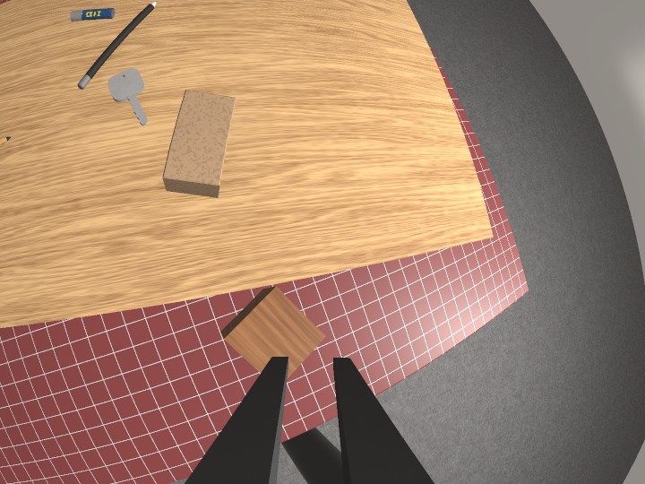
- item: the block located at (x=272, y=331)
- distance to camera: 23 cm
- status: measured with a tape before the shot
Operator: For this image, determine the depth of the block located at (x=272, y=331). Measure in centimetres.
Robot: The depth is 23 centimeters.
